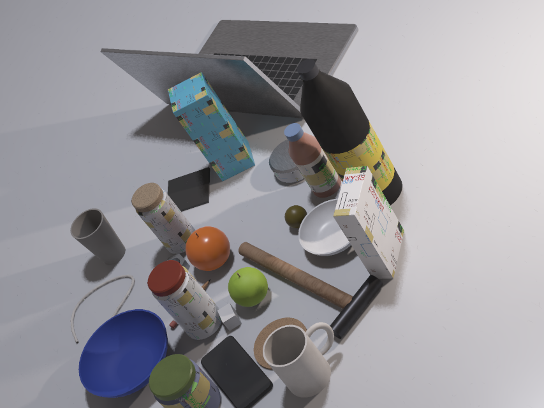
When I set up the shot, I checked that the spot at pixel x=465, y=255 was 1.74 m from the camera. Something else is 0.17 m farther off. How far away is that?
1.91 m
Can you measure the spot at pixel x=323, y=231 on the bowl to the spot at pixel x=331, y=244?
about 0.04 m
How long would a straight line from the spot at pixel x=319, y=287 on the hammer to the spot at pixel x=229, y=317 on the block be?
about 0.16 m
